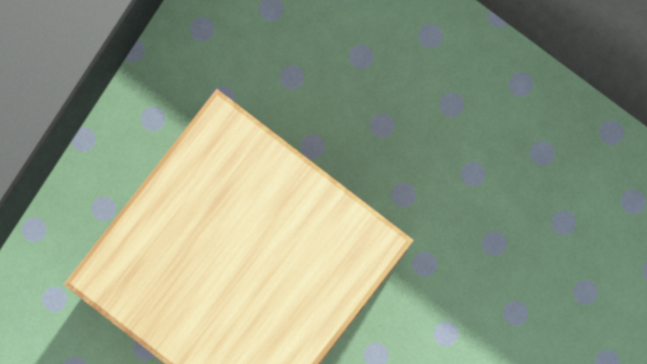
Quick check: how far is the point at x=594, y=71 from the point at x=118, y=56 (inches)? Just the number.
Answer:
4.5
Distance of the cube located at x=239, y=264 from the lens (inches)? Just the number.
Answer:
23.9
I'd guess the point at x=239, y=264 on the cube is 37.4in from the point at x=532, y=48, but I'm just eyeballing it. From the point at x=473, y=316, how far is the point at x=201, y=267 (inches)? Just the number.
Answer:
3.4
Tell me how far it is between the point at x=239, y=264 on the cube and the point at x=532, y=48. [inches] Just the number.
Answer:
4.2
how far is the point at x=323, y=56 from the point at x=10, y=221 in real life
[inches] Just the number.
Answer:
3.4
